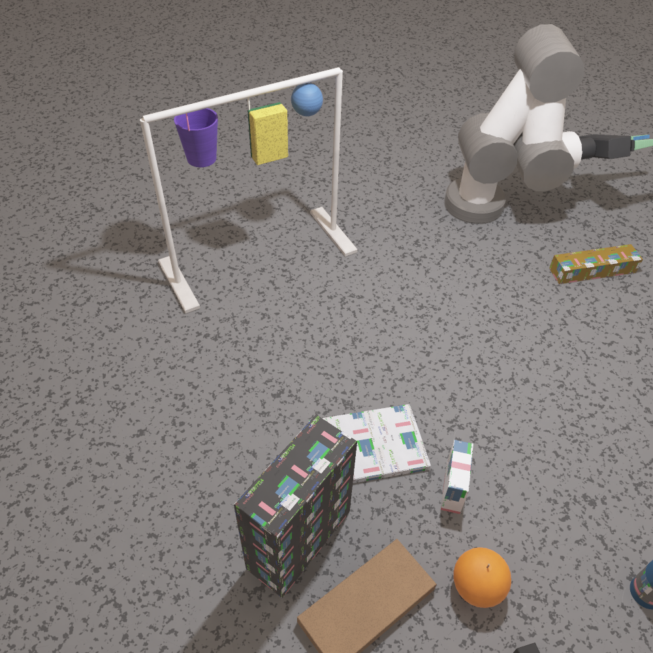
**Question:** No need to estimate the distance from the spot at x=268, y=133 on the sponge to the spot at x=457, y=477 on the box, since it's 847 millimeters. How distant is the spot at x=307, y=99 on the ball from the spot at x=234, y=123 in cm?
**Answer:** roughly 81.6 cm

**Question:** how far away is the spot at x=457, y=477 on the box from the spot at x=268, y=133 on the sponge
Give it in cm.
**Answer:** 84.7 cm

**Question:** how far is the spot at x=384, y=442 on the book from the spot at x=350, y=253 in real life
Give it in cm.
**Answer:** roughly 60.5 cm

